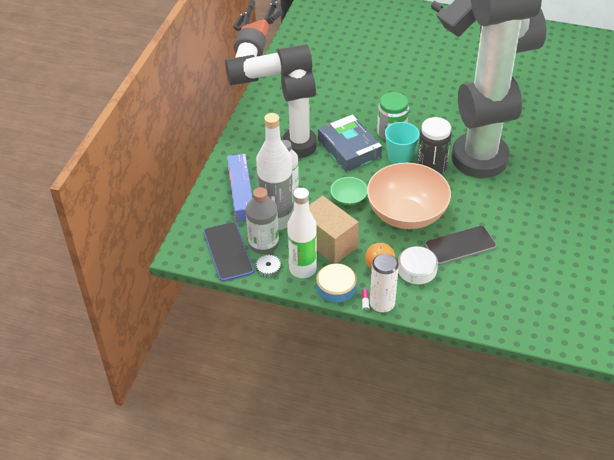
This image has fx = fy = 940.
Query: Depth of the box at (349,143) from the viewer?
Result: It's about 2.25 m away.
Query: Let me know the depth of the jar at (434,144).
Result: It's 2.15 m away.
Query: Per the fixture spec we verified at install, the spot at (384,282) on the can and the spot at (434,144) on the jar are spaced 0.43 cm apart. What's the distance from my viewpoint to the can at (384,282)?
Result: 1.88 m.
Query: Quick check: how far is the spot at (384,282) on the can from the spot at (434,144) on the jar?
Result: I think there's been a mix-up: it looks like 0.43 m, not 0.43 cm.
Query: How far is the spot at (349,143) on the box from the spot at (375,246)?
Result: approx 0.35 m
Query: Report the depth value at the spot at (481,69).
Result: Around 2.04 m.
